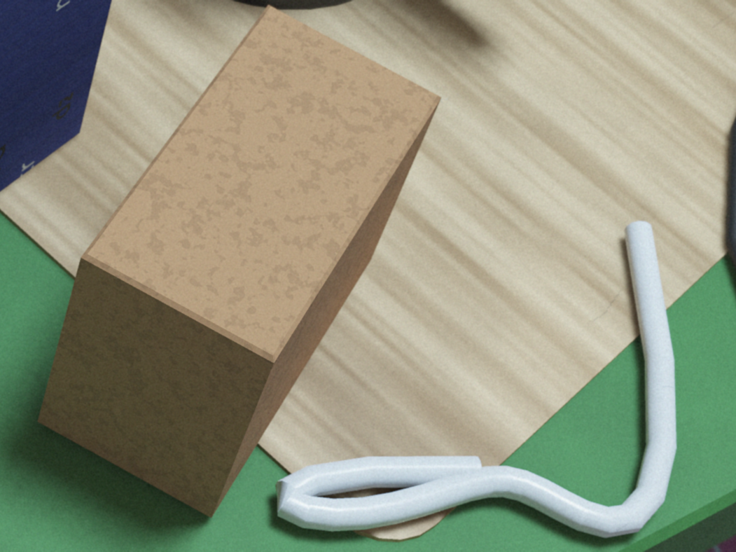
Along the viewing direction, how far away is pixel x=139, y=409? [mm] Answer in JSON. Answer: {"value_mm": 420}
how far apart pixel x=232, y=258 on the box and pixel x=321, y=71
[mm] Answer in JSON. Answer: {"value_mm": 52}
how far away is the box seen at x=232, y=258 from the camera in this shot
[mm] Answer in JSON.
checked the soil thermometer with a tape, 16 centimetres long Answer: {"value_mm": 402}
